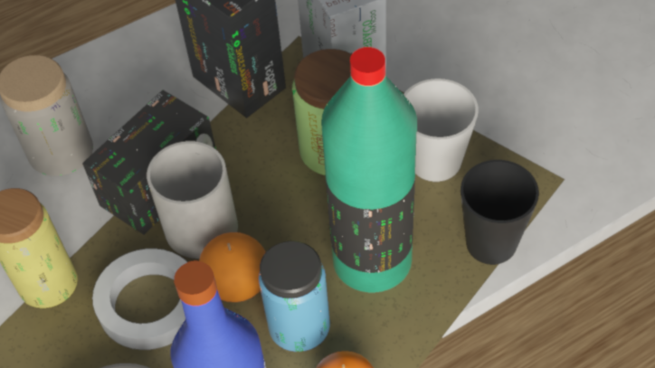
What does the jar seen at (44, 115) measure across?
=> That'd be about 73 mm.
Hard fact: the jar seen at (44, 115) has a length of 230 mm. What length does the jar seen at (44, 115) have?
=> It's 230 mm long.
